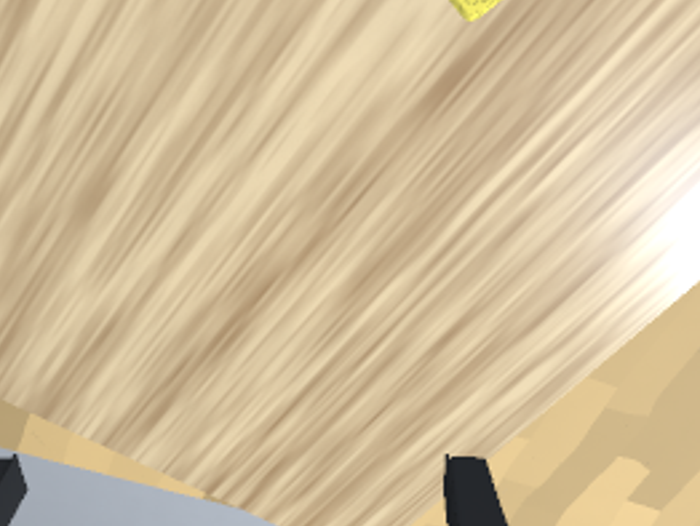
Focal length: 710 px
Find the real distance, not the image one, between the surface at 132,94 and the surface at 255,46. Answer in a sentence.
As the crow flies, the surface at 132,94 to the surface at 255,46 is 4.5 centimetres.

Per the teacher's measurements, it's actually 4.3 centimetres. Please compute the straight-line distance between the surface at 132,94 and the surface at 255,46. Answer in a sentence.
The 3D distance between the surface at 132,94 and the surface at 255,46 comes to 4.3 centimetres.

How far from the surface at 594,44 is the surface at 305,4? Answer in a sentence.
Going straight from the surface at 305,4 to the surface at 594,44 covers 8.9 centimetres.

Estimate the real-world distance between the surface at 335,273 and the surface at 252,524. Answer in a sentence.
Between the surface at 335,273 and the surface at 252,524, the distance is 153.1 centimetres.

